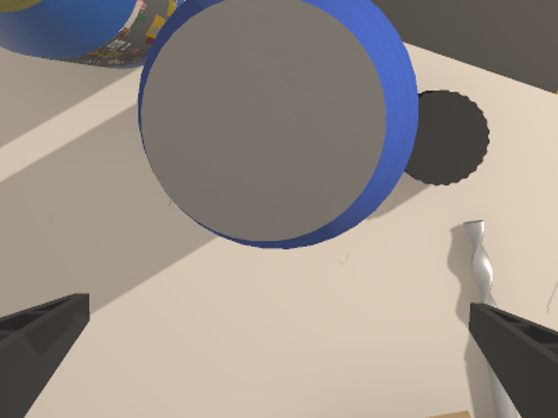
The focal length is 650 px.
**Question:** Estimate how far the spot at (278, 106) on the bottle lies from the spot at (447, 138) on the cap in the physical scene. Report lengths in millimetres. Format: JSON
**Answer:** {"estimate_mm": 150}

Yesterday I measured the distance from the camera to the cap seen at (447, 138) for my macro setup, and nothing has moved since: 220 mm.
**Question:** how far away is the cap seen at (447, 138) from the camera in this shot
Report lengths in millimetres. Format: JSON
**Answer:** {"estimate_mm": 220}

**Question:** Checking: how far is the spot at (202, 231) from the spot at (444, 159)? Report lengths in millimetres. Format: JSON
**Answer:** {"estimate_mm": 93}

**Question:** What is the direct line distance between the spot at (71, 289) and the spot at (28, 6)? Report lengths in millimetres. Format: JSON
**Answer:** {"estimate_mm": 136}

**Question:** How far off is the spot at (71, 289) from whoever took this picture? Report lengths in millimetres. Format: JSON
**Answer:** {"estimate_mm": 255}

